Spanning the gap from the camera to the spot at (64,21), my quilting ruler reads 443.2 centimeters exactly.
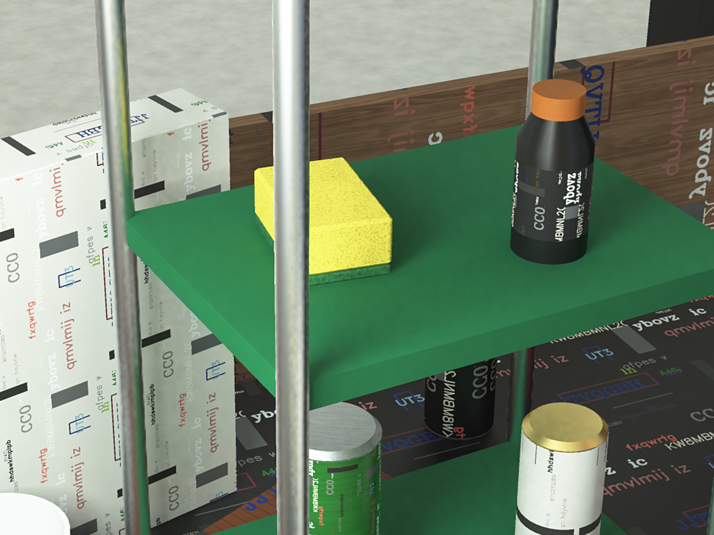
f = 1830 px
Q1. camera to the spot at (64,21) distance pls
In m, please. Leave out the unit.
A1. 4.432

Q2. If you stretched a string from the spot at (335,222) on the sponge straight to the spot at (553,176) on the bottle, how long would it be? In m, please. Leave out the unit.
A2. 0.125

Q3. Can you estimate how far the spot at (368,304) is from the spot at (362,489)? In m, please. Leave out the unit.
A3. 0.172

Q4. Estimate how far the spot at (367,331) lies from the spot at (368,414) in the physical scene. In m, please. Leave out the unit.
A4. 0.182

